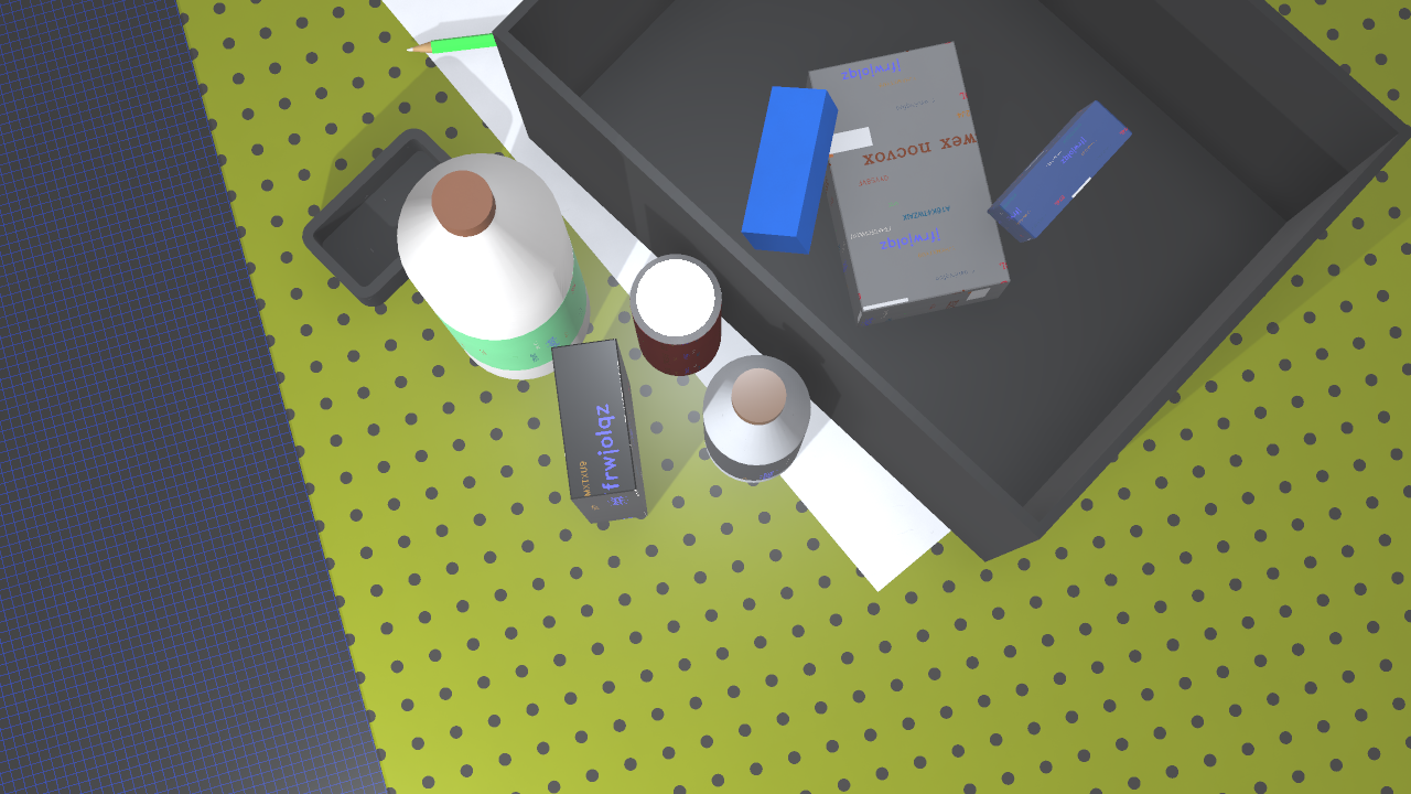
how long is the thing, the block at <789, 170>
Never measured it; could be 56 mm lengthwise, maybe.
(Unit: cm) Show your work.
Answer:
Distance ≈ 123.5 cm
Edges: (773, 250), (807, 88)
Span in the image = √((807 - 773)² + (250 - 88)²) = 166 px
Focal length ≈ 2040 px
Actual span = distance · span in the image / focal length = 123.5 · 166 / 2040 = 10.0 cm
